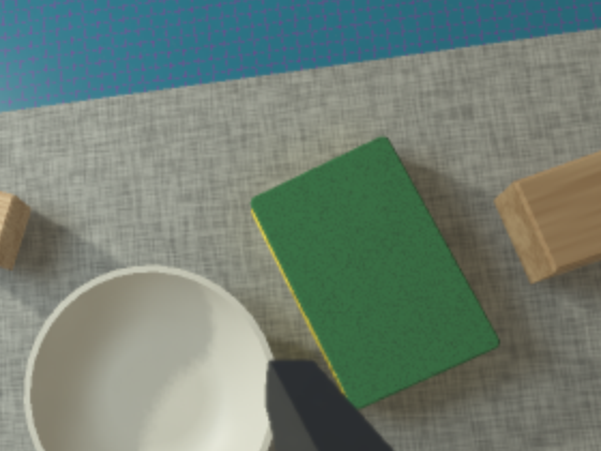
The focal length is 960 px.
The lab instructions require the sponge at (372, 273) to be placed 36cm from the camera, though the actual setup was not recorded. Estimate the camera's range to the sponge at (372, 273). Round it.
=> 44cm
